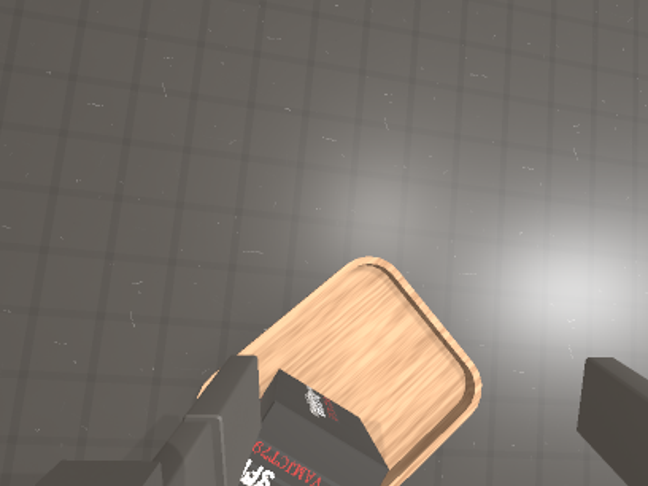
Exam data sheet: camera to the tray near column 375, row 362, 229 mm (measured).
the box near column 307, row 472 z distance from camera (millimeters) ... 150
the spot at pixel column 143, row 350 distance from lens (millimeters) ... 222
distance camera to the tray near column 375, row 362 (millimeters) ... 229
